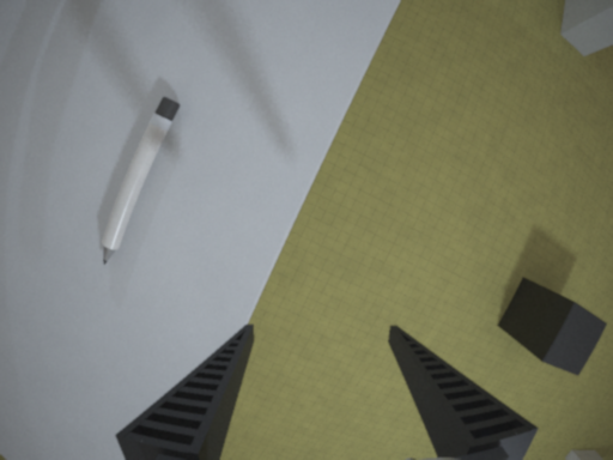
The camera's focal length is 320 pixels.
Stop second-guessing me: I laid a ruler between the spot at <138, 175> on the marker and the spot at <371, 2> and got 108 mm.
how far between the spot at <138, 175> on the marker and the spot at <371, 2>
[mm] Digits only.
108
